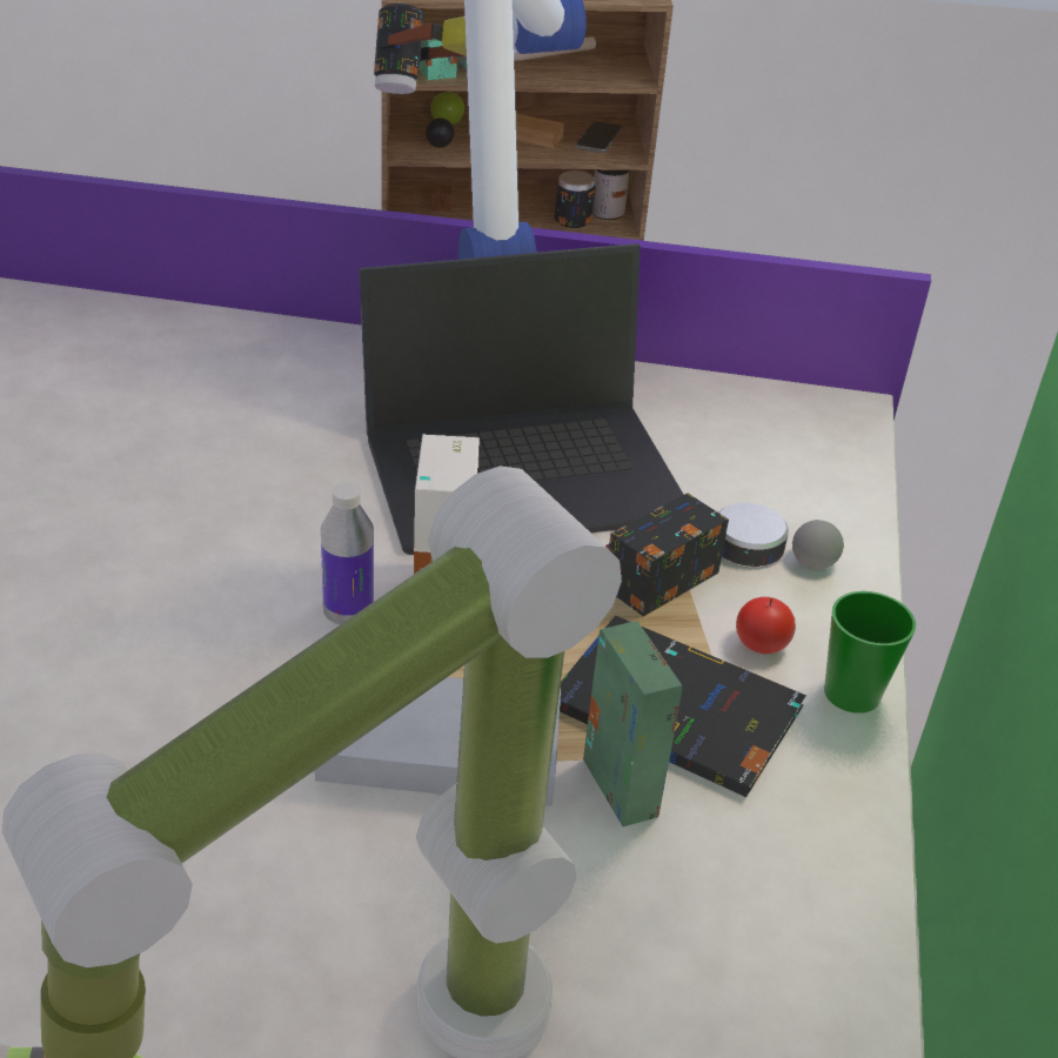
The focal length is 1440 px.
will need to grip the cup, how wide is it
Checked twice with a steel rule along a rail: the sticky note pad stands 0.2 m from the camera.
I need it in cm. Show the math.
Depth ≈ 142.0 cm
Edges: (830, 635), (896, 668)
Span in pixels = √((896 − 830)² + (668 − 635)²) = 74 px
Actual span = depth × span in pixels / focal length = 142.0 × 74 / 1440 = 7.3 cm
